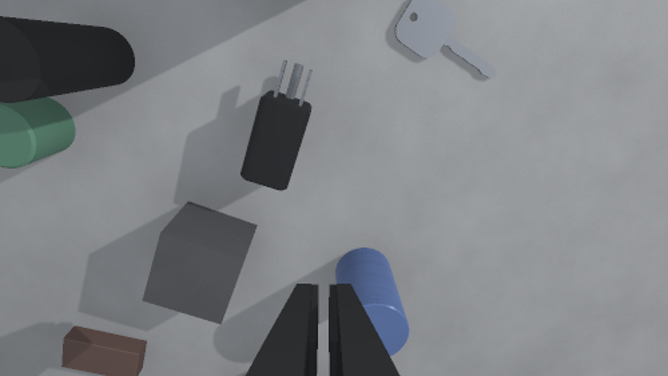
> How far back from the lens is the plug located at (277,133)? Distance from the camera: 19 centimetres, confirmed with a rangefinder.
19 centimetres.
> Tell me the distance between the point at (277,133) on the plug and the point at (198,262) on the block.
About 7.9 centimetres.
